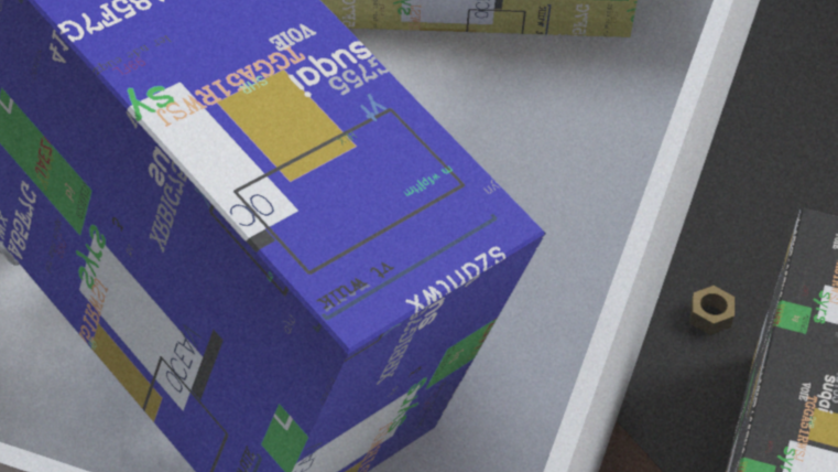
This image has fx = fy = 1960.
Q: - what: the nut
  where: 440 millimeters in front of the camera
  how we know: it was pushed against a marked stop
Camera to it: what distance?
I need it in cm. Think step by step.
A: Distance ~ 44.0 cm (from the question)
No estimate is needed, so the answer is 44.0 cm.
